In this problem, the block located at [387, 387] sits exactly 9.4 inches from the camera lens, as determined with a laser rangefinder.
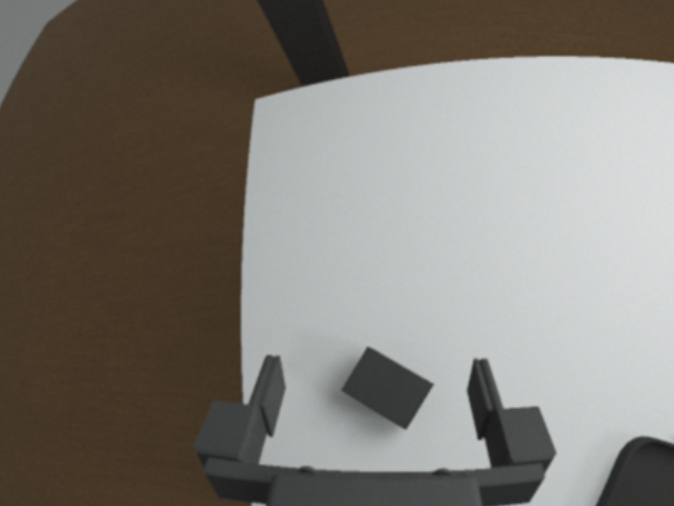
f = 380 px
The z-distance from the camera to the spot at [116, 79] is 61 inches.
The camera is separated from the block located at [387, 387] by 9.4 inches.
